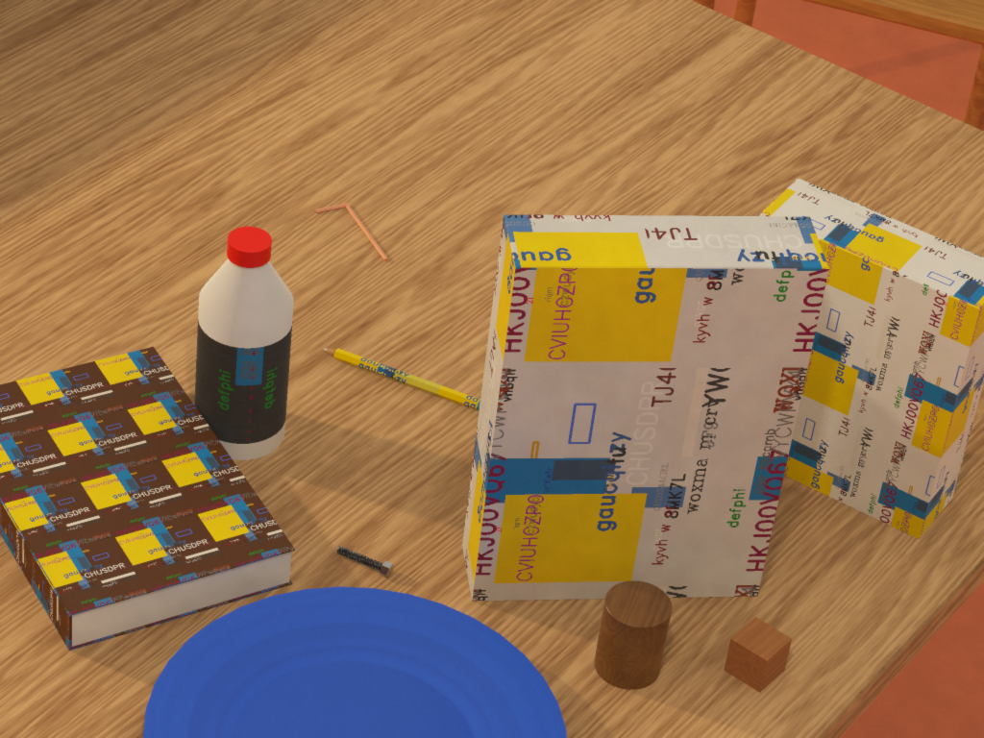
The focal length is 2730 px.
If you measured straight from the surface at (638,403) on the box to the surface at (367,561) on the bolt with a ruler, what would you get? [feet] 0.8
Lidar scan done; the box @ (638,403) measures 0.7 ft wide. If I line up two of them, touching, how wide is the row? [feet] 1.4
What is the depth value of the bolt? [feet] 6.3
